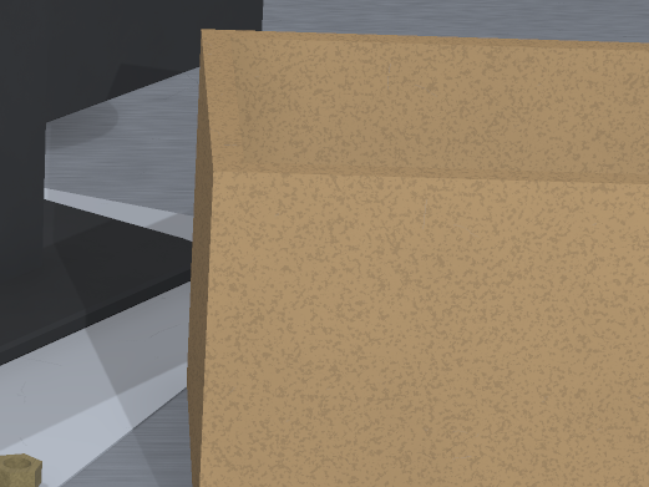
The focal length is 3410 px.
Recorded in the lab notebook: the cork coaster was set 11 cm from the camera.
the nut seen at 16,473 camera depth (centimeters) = 145
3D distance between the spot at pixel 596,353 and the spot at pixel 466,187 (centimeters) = 9
